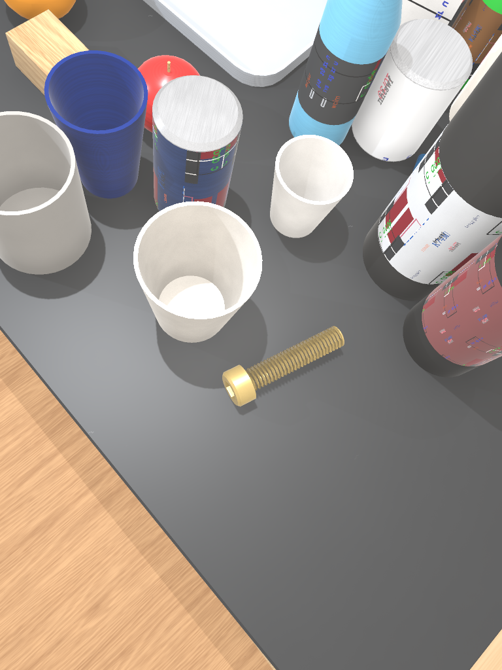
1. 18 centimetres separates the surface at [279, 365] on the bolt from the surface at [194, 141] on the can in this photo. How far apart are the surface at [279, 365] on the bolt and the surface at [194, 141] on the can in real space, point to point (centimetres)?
18
